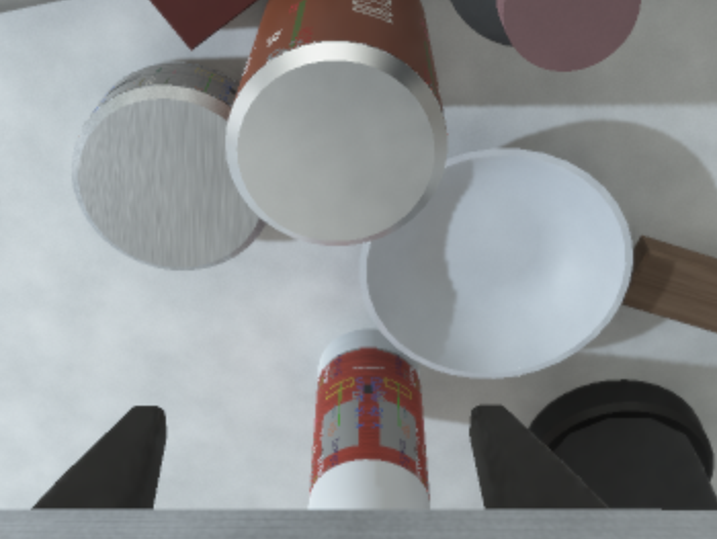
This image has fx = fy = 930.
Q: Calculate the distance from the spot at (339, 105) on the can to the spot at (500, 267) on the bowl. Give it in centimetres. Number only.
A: 18.5
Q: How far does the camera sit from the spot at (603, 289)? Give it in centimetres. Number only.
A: 41.3
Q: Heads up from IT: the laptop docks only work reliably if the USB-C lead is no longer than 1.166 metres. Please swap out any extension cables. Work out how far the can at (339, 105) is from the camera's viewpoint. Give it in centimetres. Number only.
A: 26.3
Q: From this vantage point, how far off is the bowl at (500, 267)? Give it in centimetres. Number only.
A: 42.9
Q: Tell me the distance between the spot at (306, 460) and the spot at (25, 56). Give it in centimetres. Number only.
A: 25.1
